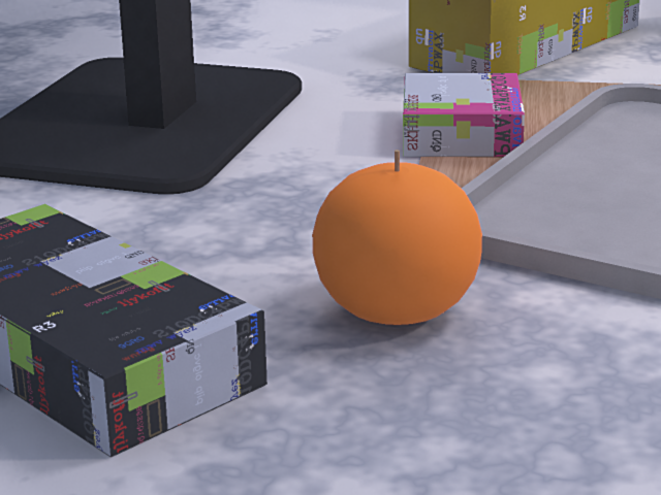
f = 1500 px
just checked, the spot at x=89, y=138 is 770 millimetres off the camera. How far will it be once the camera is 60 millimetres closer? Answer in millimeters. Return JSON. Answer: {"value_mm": 710}
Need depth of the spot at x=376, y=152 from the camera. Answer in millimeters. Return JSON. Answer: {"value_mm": 768}
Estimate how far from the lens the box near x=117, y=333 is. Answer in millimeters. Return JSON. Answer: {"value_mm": 524}
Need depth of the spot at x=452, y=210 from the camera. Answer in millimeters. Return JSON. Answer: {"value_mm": 567}
